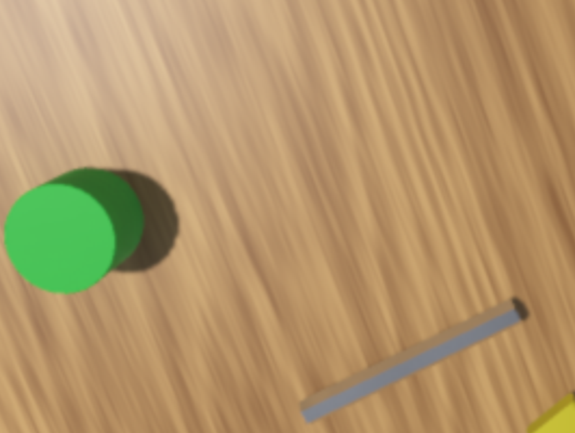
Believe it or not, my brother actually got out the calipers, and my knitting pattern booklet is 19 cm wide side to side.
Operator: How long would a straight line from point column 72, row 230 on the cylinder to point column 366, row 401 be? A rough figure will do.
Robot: 11 cm
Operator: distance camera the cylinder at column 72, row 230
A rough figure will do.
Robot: 32 cm
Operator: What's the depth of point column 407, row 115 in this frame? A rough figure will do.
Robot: 32 cm
